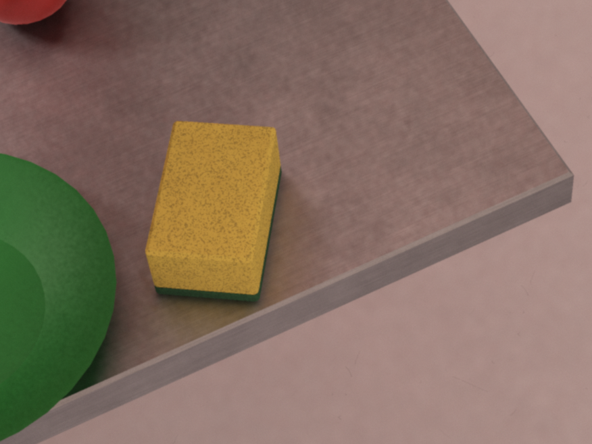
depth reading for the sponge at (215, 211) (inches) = 35
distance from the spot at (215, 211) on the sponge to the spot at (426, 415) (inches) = 29
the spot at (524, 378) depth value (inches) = 63
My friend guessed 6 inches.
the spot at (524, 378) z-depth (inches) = 63
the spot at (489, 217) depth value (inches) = 37
